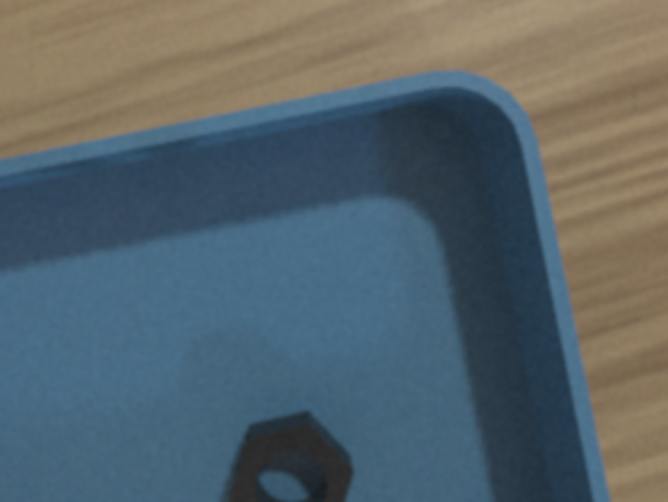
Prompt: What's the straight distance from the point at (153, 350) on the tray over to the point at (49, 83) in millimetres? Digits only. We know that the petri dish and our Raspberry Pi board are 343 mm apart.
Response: 71

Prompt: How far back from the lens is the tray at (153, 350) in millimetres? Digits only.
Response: 218

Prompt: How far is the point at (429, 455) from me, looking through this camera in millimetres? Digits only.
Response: 223

